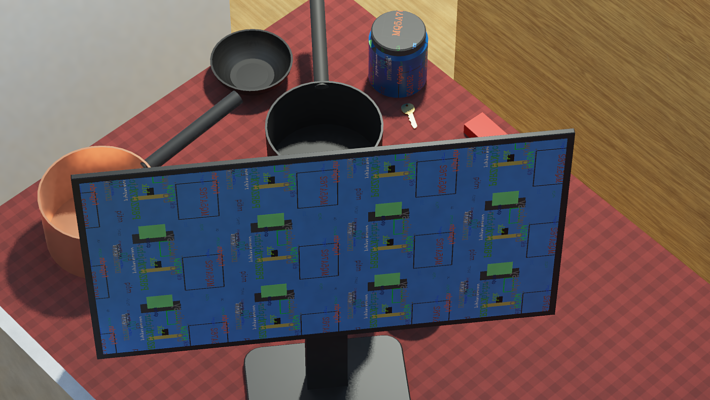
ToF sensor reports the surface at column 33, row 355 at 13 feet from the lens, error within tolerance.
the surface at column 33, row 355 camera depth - 13 feet.
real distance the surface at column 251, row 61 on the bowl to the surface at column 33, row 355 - 3.2 feet.
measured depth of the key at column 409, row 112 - 15.2 feet.
